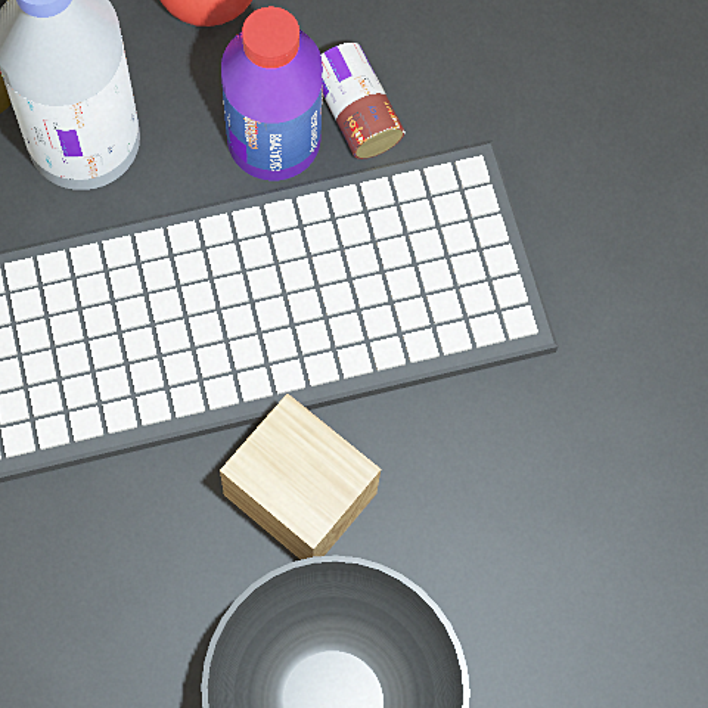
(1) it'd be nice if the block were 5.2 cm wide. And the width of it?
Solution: 6.9 cm
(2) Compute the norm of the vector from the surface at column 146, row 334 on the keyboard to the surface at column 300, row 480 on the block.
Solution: 13.1 cm
